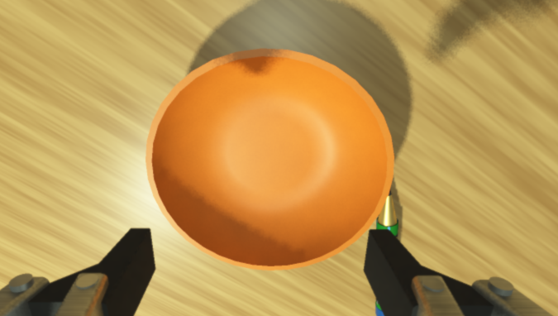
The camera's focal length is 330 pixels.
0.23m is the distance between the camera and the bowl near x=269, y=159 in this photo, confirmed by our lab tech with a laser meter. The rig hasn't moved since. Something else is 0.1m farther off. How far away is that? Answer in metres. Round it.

0.33m

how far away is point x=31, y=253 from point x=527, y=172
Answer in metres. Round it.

About 0.4m

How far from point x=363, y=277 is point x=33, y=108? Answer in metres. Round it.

About 0.29m

